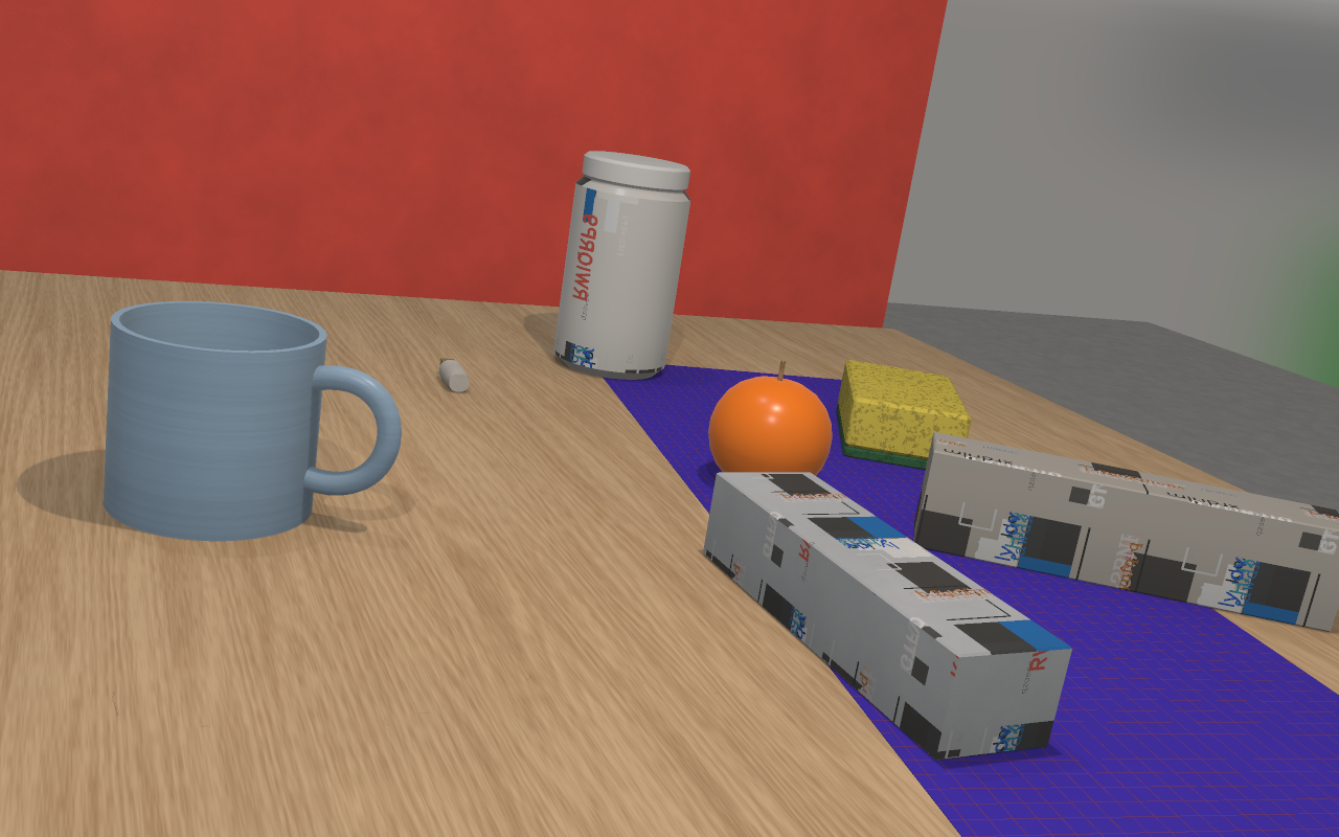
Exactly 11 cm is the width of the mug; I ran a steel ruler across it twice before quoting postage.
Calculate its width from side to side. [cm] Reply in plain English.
11 cm
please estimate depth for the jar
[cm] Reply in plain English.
The depth is 82.3 cm.
